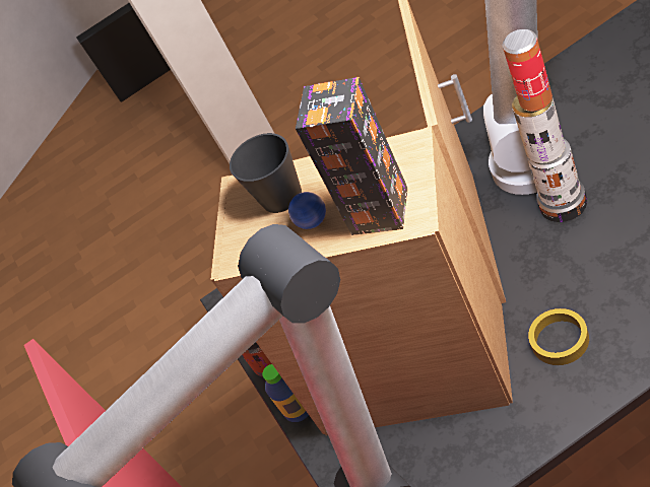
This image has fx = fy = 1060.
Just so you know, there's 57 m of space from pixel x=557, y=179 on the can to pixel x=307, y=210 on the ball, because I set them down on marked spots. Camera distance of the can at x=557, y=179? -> Approx. 1.8 m.
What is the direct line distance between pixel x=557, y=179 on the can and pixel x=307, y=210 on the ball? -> I think there's been a mix-up: it looks like 0.57 m, not 57 m.
